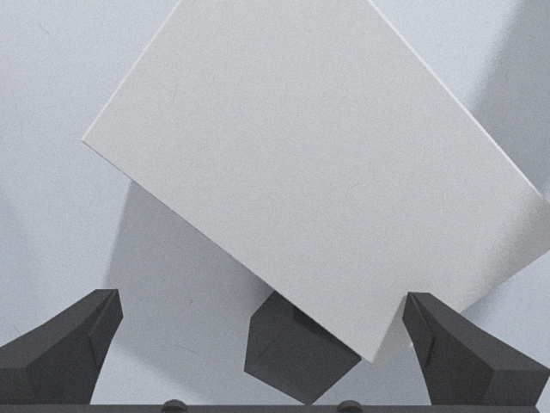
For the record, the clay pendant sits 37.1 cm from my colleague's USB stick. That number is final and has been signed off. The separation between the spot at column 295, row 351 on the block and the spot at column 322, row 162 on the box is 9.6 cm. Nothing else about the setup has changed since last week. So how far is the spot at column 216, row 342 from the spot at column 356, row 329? 10.9 cm.
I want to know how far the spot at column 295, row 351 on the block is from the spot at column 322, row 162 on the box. 9.6 cm.
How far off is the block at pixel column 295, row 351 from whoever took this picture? 16.3 cm.
